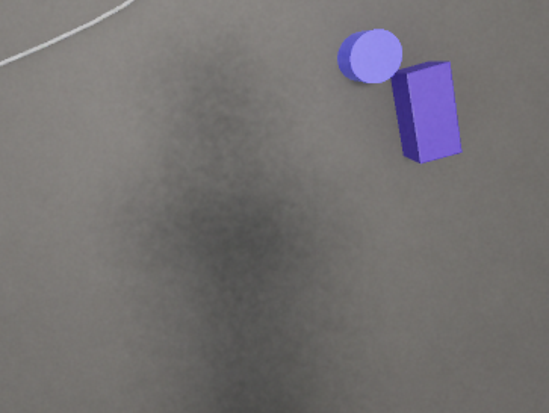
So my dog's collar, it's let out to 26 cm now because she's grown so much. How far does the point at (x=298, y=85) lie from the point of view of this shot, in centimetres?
40.3
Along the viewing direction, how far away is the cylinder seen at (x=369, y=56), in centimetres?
37.3
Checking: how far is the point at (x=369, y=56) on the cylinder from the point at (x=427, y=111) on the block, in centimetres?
5.8
